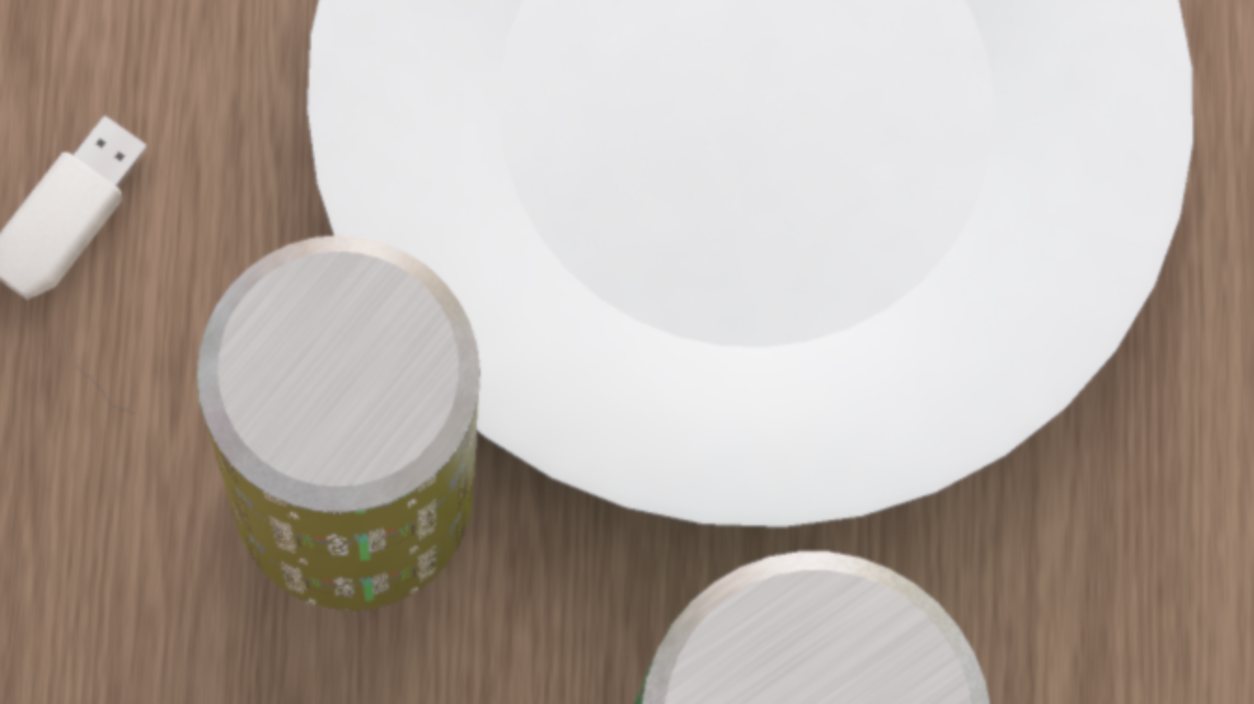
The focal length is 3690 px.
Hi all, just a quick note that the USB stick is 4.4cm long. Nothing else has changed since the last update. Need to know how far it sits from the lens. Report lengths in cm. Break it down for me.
Actual size ≈ 4.4 cm, as given
Opposite edges: (7, 286), (126, 132)
Size in pixels = √((126 − 7)² + (286 − 132)²) = 195 px
Distance from the camera = focal length × actual size ÷ size in pixels = 3690 × 4.4 ÷ 195 = 83.3 cm
